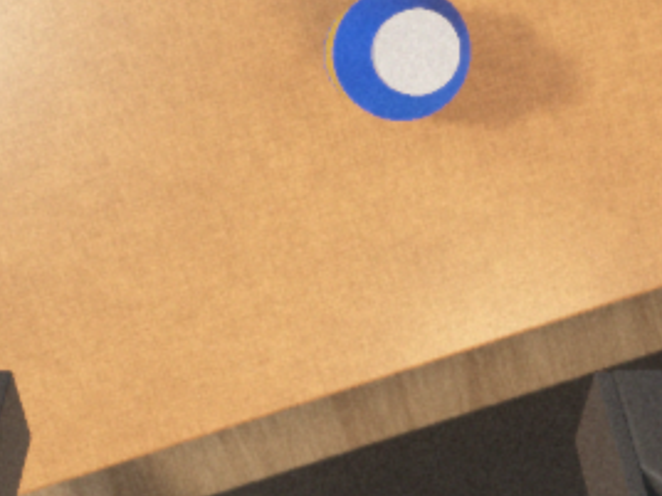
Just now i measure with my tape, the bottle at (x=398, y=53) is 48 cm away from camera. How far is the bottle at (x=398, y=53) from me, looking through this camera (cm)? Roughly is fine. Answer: 48 cm.
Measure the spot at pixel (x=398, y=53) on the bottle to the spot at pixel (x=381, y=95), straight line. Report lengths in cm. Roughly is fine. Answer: Around 4 cm.
